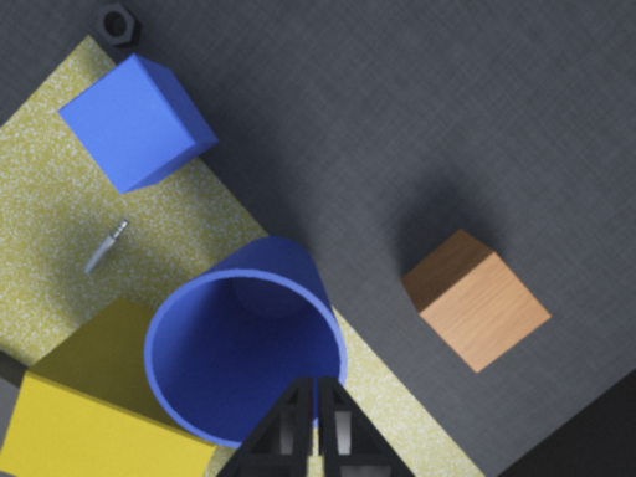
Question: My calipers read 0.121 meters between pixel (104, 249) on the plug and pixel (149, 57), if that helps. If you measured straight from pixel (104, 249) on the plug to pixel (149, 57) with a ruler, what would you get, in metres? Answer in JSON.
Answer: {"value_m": 0.121}

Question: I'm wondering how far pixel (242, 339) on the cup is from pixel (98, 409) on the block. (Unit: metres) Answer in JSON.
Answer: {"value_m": 0.08}

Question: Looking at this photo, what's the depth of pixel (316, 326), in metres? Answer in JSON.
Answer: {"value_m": 0.223}

